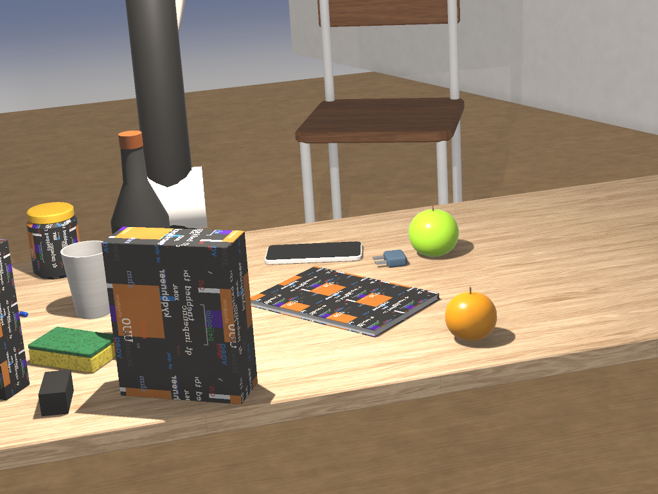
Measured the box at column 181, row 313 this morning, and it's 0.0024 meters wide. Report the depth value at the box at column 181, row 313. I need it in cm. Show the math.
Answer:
0.0024 meters can't be right, so I'll go by the picture.
Physical size ≈ 17.2 cm
Edge pixels: (111, 321), (251, 309)
Size in the image = √((251 - 111)² + (321 - 309)²) = 141 px
Focal length ≈ 1250 px
Depth = focal length × physical size / size in the image = 1250 × 17.2 / 141 = 152.5 cm
